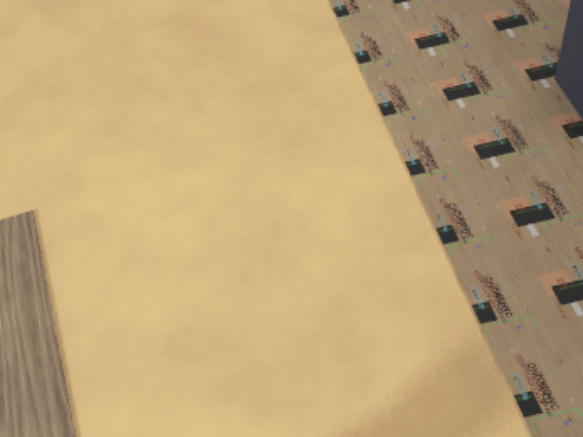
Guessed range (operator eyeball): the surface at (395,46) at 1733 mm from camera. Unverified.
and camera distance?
In camera coordinates, the surface at (395,46) has a depth of 1850 mm.
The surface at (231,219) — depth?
Relative to the camera, the surface at (231,219) sits at a depth of 444 mm.
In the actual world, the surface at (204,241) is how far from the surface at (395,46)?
The distance from the surface at (204,241) to the surface at (395,46) is 1487 mm.
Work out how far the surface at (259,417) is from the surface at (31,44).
Measured point to point, the surface at (259,417) and the surface at (31,44) are 321 mm apart.
